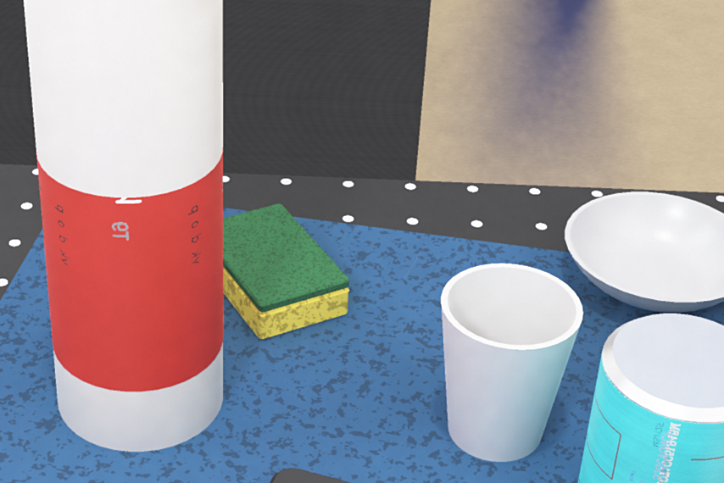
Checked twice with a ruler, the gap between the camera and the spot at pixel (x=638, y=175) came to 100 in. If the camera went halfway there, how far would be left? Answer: 50 in
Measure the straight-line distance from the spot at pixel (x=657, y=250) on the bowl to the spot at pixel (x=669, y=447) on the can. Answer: 12 in
